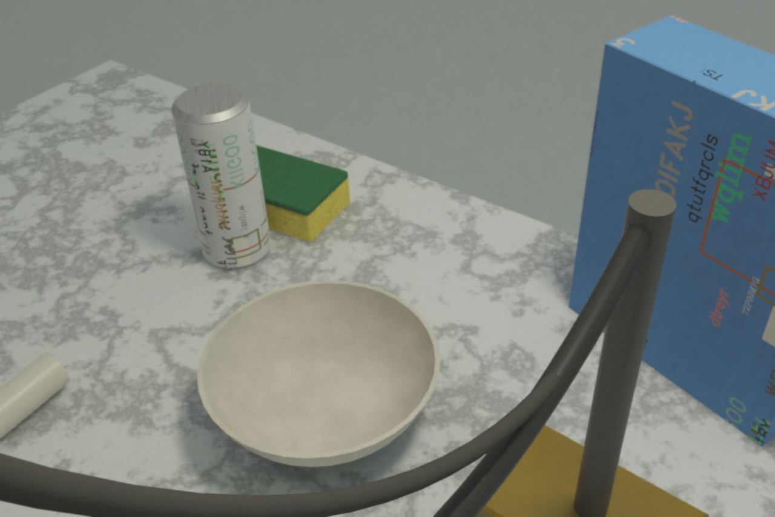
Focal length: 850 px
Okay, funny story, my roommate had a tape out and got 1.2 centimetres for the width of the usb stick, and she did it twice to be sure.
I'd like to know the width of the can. Roughly 5.1 centimetres
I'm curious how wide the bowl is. Roughly 14.3 centimetres
